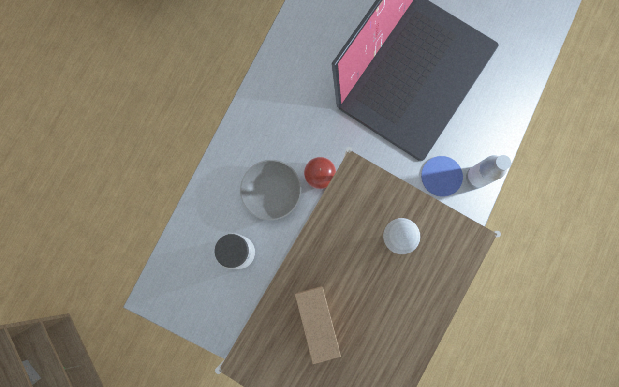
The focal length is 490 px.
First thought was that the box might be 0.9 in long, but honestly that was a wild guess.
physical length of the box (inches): 4.1
